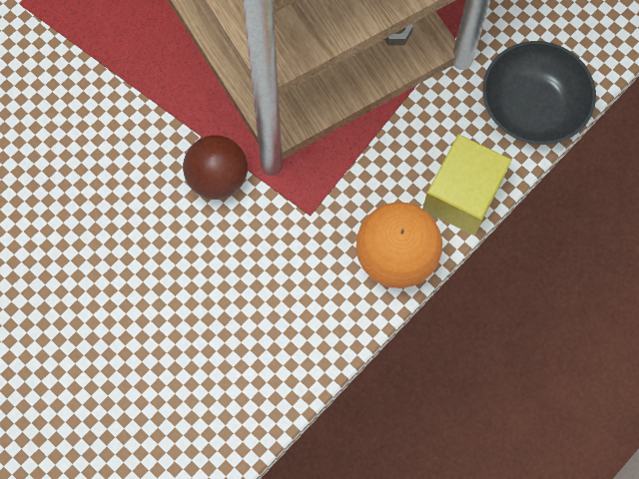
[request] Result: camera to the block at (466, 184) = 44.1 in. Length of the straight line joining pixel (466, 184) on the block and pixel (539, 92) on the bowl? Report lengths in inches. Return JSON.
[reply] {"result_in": 6}
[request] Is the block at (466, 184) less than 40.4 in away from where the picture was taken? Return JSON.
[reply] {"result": false}
